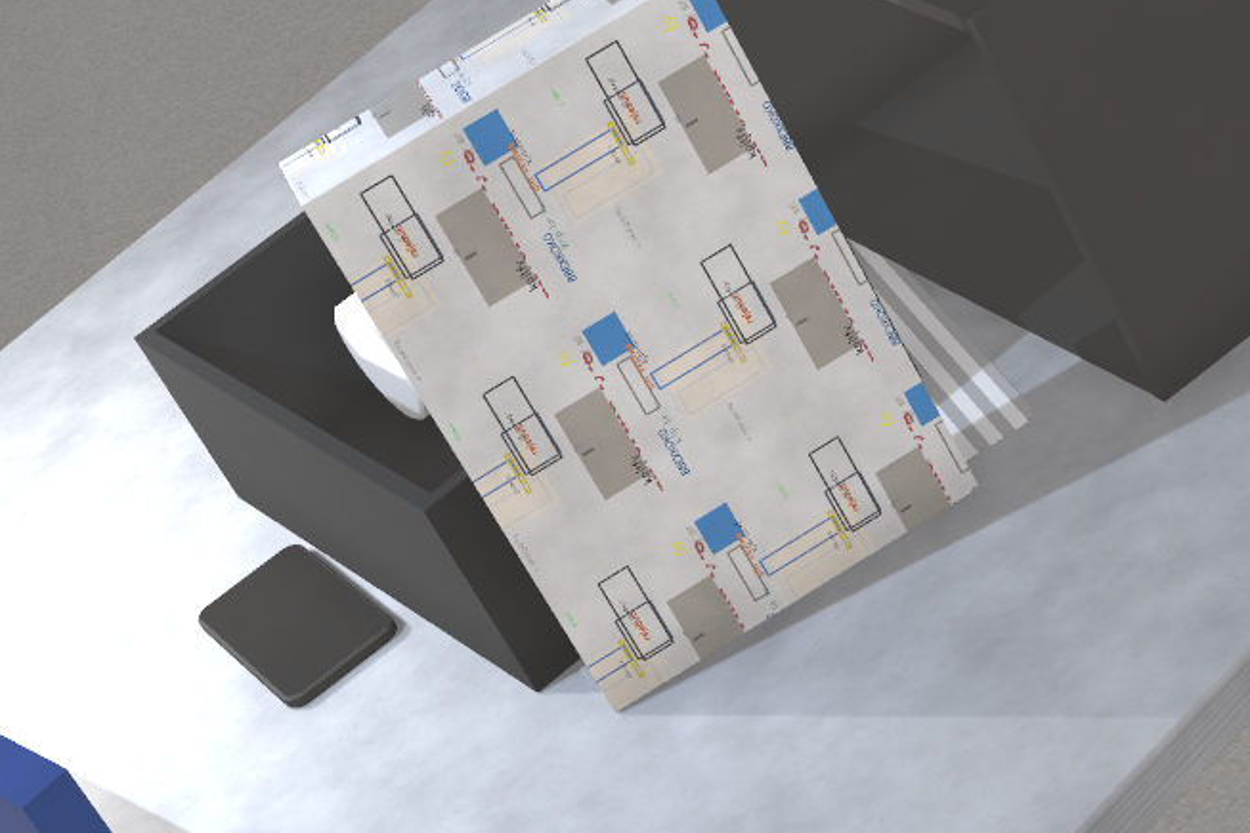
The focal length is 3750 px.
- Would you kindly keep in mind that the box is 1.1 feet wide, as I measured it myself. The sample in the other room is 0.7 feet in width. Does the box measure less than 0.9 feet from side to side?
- no
